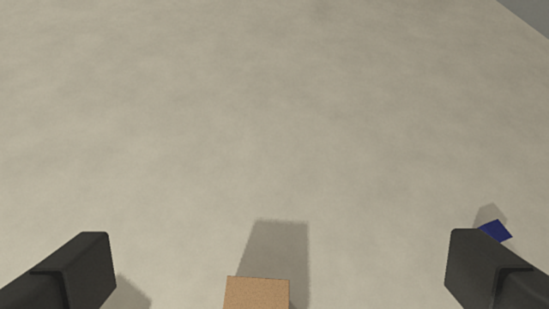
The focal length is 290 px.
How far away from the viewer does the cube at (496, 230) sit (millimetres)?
371

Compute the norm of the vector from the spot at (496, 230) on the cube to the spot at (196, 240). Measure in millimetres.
384

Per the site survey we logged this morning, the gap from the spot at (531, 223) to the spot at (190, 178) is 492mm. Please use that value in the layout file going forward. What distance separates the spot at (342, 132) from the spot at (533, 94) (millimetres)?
429

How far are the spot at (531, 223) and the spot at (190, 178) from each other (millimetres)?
492

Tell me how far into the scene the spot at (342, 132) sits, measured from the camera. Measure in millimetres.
484

